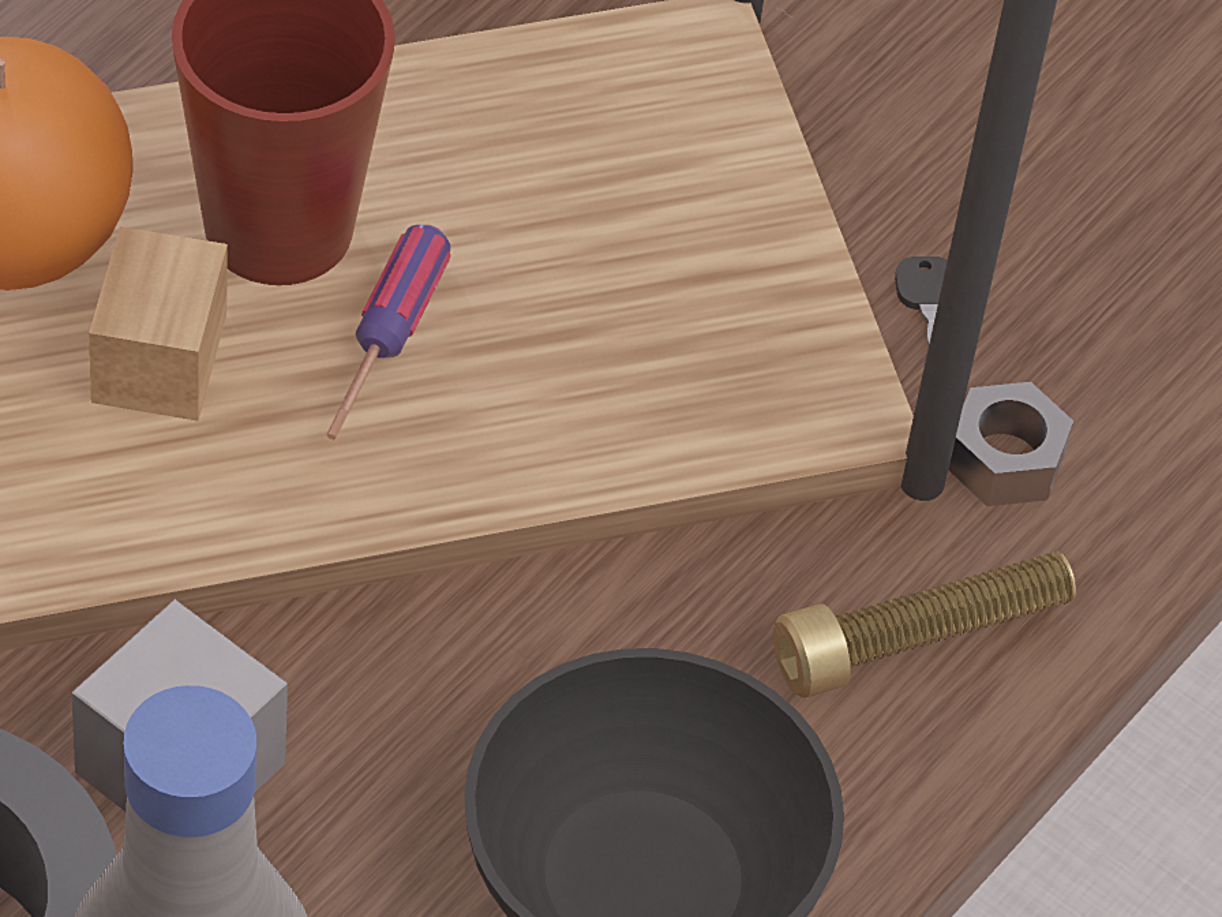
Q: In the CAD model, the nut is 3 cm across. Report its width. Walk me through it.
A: True size = 3.0 cm (your figure)
No estimate is needed, so the answer is 3.0 cm.
